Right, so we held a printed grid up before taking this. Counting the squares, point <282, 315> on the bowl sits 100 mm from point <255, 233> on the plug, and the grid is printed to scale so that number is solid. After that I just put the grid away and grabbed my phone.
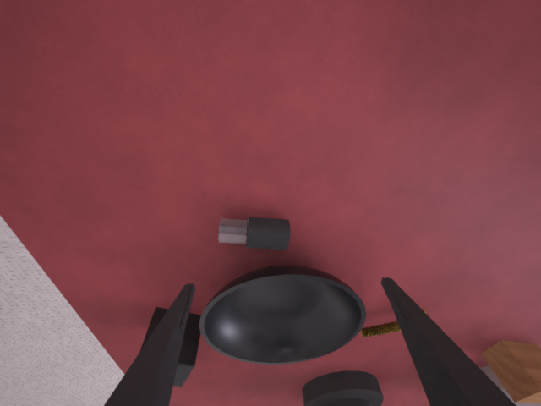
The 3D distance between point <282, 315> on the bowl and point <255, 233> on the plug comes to 100 mm.
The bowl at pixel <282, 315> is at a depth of 196 mm.
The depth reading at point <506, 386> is 237 mm.
